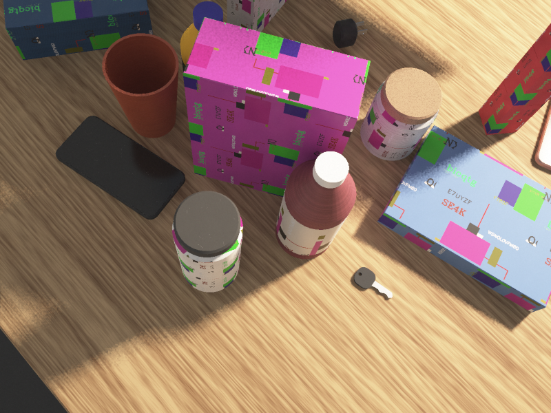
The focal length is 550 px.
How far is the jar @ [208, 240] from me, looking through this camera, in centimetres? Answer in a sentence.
That's 47.2 cm.
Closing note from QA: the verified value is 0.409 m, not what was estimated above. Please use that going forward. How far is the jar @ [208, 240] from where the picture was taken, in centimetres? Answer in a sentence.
I'll go with the given 40.9 cm.
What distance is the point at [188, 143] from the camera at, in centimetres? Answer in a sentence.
The depth is 58 cm.
